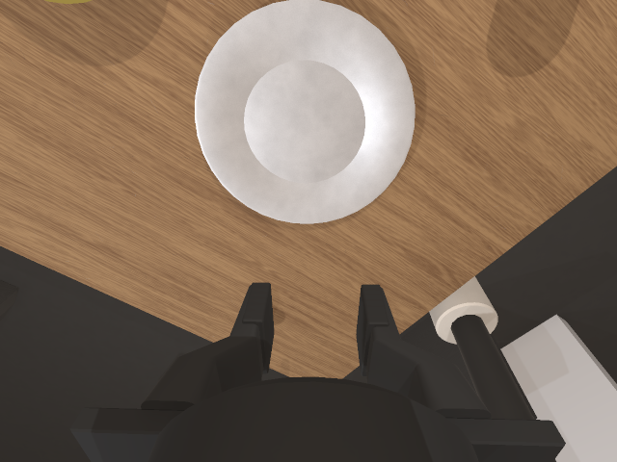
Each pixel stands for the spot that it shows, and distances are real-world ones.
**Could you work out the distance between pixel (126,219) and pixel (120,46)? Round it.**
21cm.

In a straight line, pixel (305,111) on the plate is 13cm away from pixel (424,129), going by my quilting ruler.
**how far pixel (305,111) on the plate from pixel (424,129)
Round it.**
13cm.

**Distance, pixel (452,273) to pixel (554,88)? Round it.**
24cm.

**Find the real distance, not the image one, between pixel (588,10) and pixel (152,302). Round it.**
62cm.

